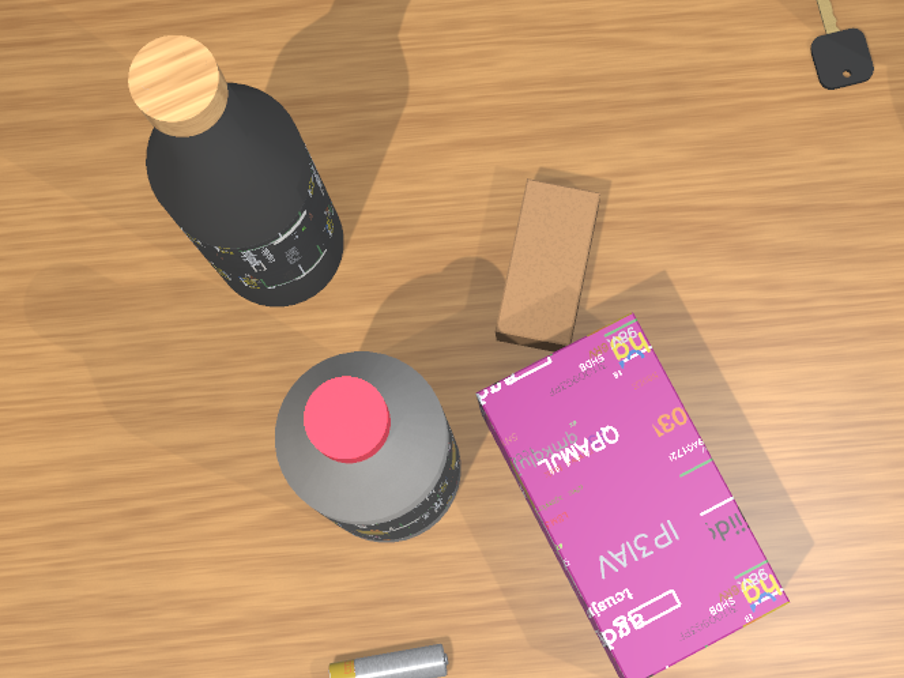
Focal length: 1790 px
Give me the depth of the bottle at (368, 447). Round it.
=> 64 centimetres
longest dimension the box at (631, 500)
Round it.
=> 14 centimetres
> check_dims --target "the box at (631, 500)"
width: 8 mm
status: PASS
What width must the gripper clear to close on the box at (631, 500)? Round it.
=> Roughly 8 centimetres. The 8 mm figure must have the wrong number or unit.
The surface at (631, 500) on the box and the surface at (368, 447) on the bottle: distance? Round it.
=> 14 centimetres
